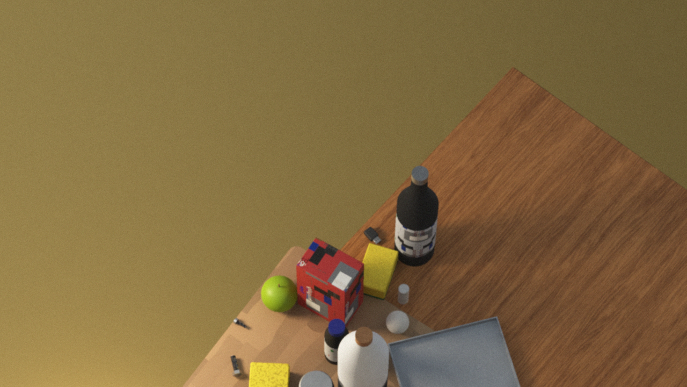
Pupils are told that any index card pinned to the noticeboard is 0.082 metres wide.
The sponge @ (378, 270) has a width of 0.05 metres.
